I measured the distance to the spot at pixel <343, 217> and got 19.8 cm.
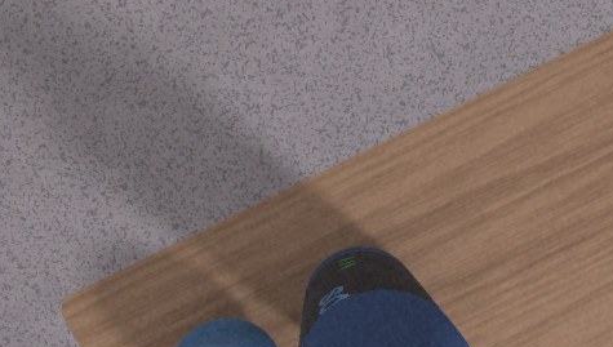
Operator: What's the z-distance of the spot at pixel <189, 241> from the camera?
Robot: 20 cm
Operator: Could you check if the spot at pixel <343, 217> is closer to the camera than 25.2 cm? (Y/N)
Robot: Y
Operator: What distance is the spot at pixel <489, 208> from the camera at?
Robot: 19.6 cm
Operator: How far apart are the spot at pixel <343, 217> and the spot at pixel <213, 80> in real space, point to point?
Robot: 7.2 cm
